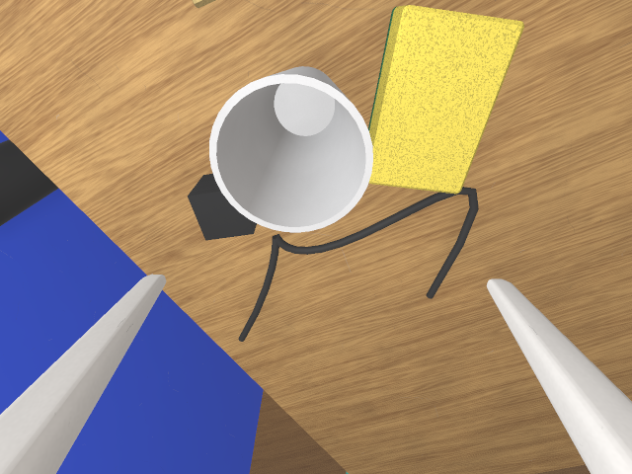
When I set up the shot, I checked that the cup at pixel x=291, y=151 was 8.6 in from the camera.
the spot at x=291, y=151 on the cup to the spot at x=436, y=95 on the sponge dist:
3.6 in
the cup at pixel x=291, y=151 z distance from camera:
8.6 in
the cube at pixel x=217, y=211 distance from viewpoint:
9.4 in
